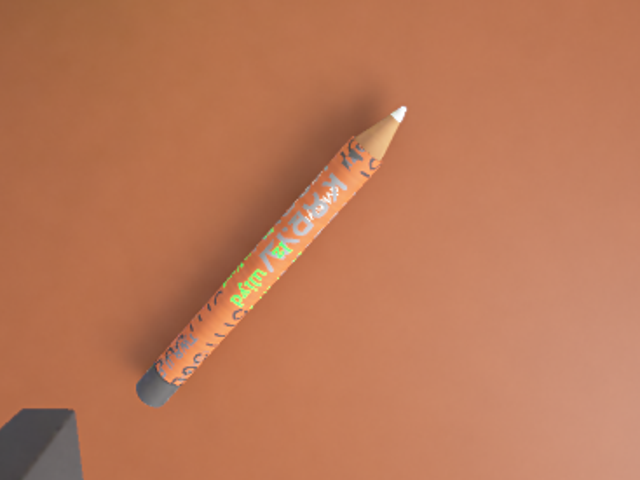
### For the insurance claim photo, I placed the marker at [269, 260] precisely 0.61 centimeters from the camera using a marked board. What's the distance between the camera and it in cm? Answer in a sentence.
Roughly 20.5 centimeters. The 0.61 centimeters figure must have the wrong number or unit.

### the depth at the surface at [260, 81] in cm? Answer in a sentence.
The surface at [260, 81] sits about 19.8 centimeters away.

